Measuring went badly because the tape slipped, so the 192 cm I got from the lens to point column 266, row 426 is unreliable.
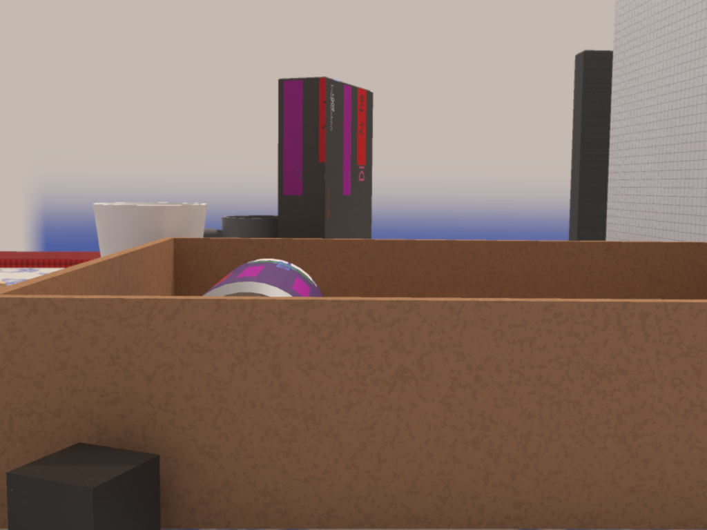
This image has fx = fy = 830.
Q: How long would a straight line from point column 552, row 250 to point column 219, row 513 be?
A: 35 cm
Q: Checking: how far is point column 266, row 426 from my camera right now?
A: 27 cm
